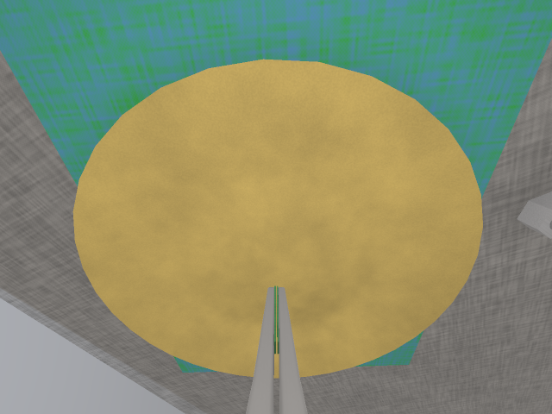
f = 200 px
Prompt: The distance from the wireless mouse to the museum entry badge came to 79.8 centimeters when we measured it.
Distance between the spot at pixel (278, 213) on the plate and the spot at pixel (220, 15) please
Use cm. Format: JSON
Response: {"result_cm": 10.6}

